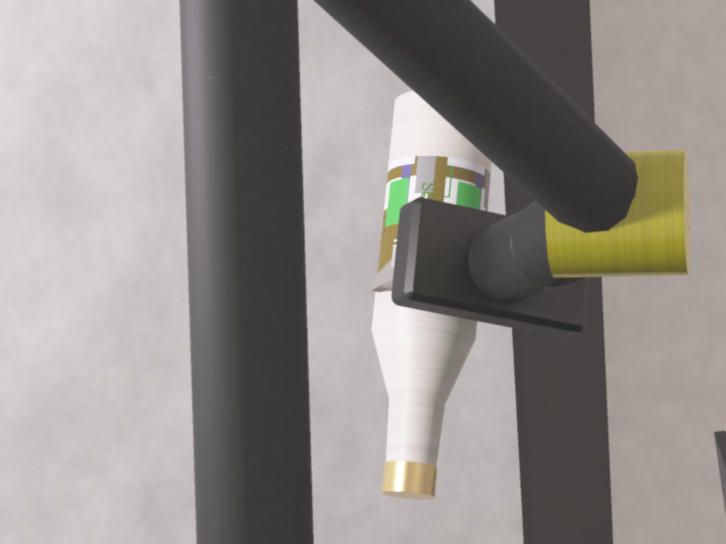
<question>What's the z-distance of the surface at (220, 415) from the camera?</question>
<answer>approx. 76.3 centimetres</answer>
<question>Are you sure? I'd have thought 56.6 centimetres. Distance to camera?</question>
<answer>approx. 76.3 centimetres</answer>
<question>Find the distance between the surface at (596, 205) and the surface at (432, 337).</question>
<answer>approx. 23.1 centimetres</answer>
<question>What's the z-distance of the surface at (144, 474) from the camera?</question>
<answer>approx. 167.2 centimetres</answer>
